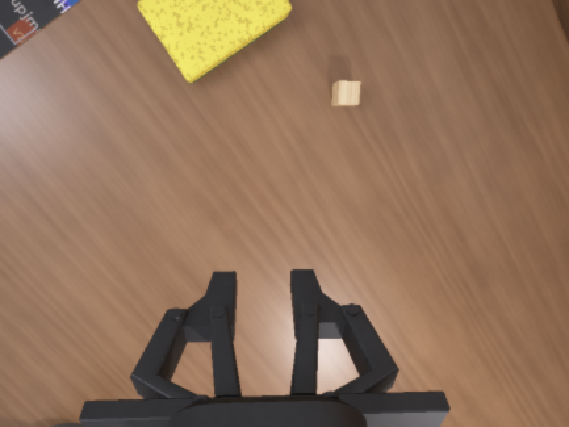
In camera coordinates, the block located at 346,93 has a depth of 36.8 centimeters.
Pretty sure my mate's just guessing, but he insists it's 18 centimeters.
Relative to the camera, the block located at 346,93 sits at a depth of 36.8 centimeters.
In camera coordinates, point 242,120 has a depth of 37.7 centimeters.
